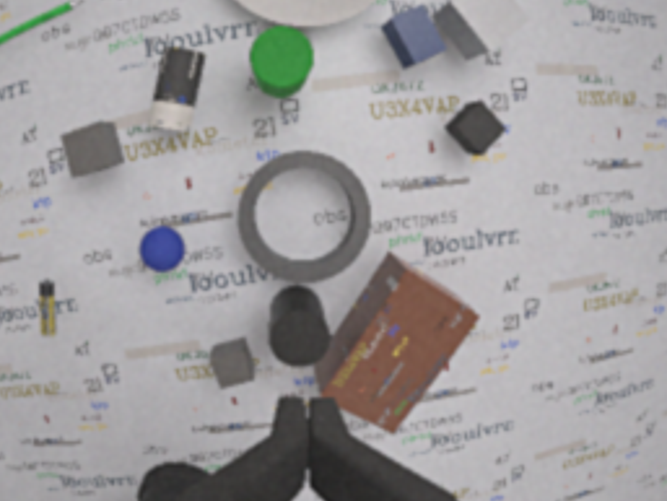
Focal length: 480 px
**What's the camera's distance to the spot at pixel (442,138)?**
Roughly 15 in from the viewpoint.

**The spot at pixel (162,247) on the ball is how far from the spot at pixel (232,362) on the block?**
It's about 4.2 in.

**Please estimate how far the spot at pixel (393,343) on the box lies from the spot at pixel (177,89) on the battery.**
Estimated: 9.6 in.

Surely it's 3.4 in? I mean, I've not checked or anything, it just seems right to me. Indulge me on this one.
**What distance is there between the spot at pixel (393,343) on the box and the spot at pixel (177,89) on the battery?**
~9.6 in

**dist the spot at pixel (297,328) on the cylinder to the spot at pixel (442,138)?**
Estimated: 7.6 in.

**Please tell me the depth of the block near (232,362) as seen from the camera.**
14.6 in or so.

